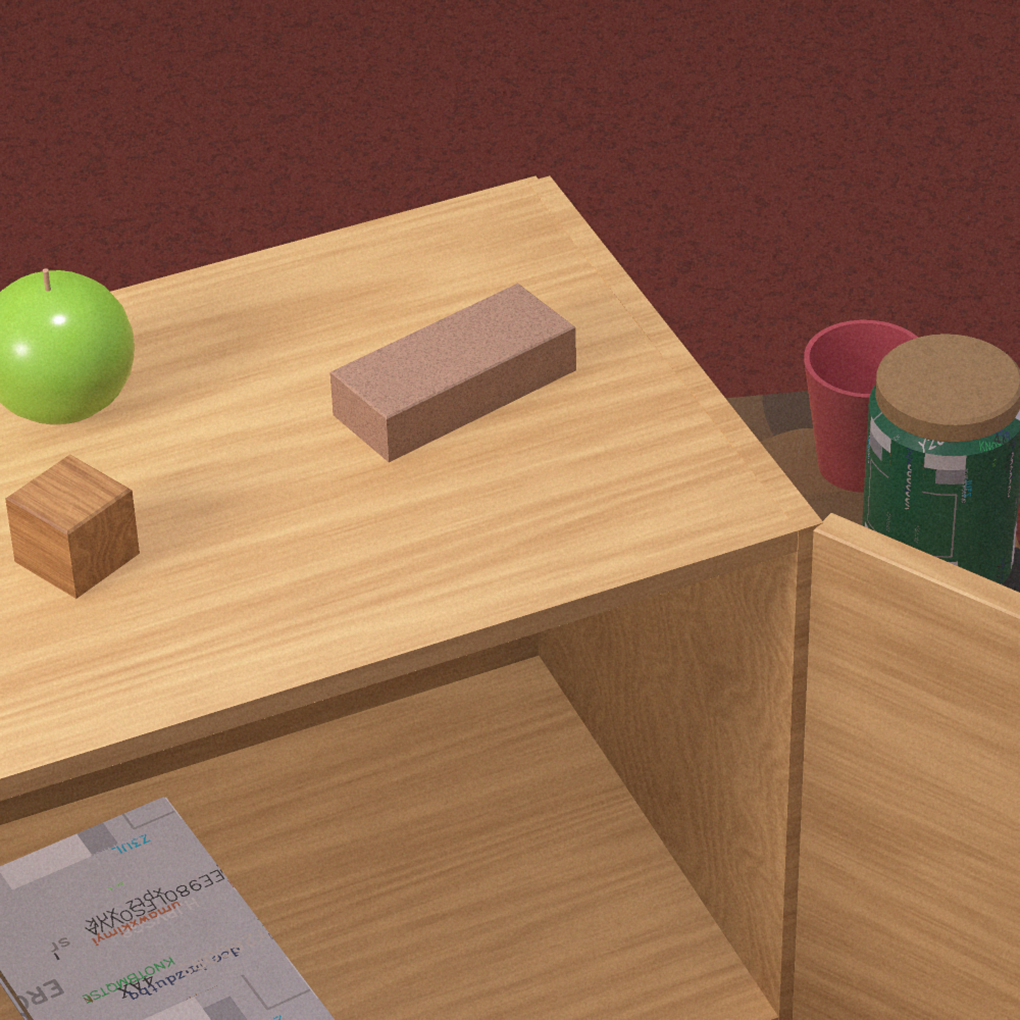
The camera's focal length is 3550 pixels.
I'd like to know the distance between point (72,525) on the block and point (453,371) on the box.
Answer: 0.19 m
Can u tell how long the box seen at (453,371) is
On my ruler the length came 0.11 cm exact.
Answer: 0.11 cm can't be right. It looks like about 0.11 m.
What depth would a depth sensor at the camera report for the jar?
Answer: 1.84 m
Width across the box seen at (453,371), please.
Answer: 0.05 m
